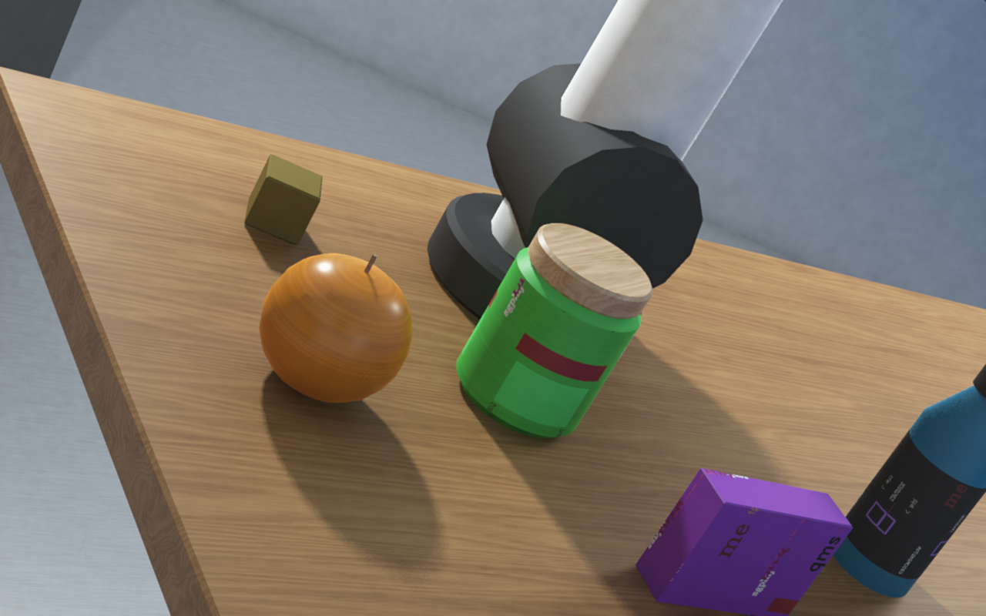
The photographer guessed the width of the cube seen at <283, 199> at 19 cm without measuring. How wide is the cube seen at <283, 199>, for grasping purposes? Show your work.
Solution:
Depth ≈ 94.0 cm
Edge pixels: (254, 187), (313, 213)
Apparent size = √((313 − 254)² + (213 − 187)²) = 64 px
Focal length ≈ 1630 px
Actual size = depth × apparent size ÷ focal length = 94.0 × 64 ÷ 1630 = 3.7 cm
